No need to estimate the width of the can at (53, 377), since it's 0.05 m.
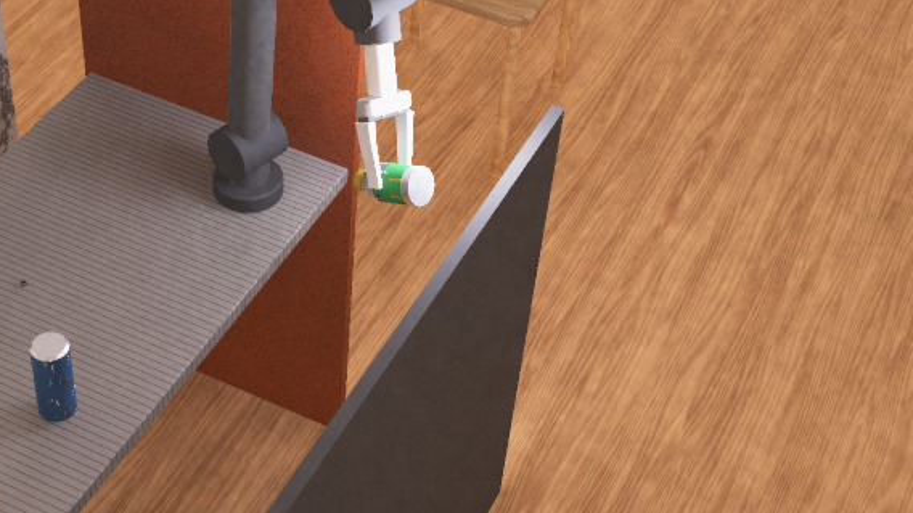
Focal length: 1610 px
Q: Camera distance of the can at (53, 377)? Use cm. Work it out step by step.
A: Actual size ≈ 5.0 cm (your figure)
Edges: (33, 379), (73, 374)
Size in the image = sqrt((73 - 33)^2 + (379 - 374)^2) = 40 px
Depth = focal length * actual size / size in the image = 1610 * 5.0 / 40 = 201.2 cm
